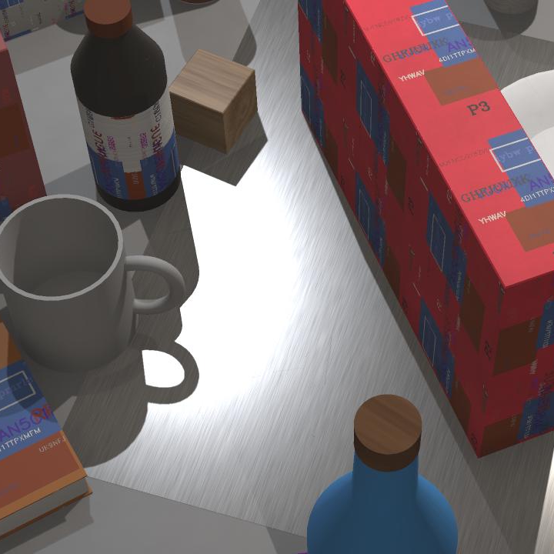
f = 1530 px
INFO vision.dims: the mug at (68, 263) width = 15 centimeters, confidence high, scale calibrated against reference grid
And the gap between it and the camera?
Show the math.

True size ≈ 15.0 cm, as given
Edge pixels: (14, 210), (129, 343)
Size in pixels = √((129 − 14)² + (343 − 210)²) = 176 px
Depth = focal length × true size / size in pixels = 1530 × 15.0 / 176 = 130.4 cm
